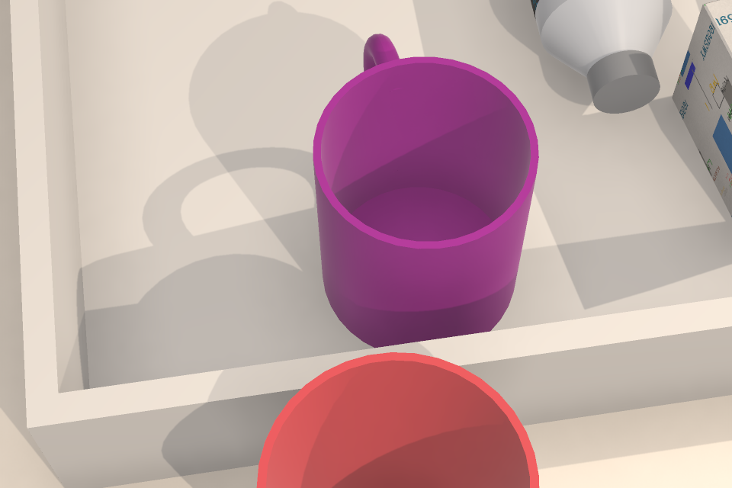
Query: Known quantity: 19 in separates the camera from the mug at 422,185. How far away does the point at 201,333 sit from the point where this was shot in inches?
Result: Approximately 18.2 in.
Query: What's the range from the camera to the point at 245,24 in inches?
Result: Approximately 20.5 in.
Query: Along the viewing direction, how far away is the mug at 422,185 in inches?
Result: 19 in.
